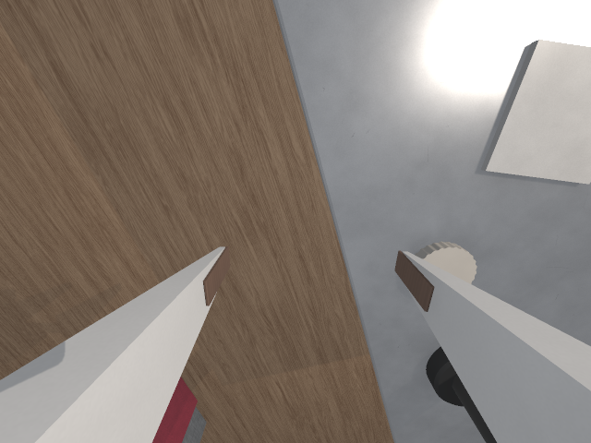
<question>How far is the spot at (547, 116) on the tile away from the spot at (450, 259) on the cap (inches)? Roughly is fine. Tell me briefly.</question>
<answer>5 in or so.</answer>
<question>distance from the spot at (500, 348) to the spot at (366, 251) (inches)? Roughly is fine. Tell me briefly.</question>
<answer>~6 in</answer>
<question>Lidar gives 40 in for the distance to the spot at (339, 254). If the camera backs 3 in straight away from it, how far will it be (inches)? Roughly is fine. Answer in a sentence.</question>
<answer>That would be 43 in.</answer>
